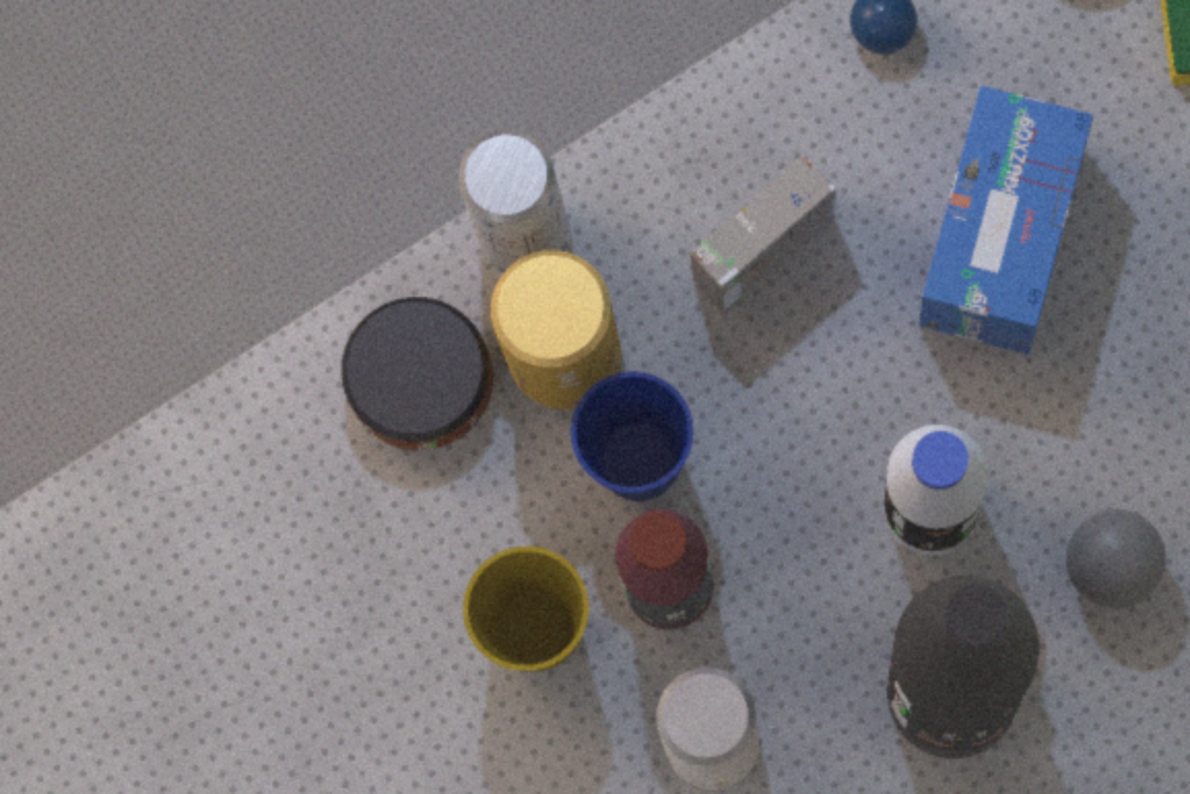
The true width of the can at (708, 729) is 0.05 m.
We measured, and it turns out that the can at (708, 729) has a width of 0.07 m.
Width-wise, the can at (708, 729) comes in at 0.07 m.
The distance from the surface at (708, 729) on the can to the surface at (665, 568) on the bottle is 0.12 m.
